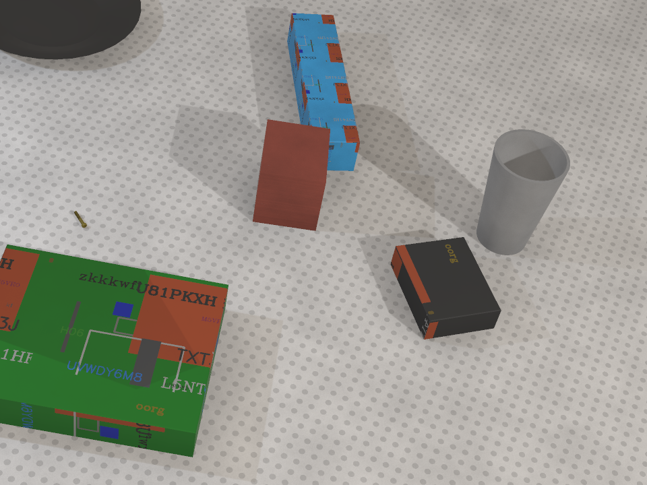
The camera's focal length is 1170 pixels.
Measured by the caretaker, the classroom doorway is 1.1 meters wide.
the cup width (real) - 0.062 meters.
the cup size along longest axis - 0.12 meters.
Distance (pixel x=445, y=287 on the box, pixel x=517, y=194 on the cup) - 0.107 meters.
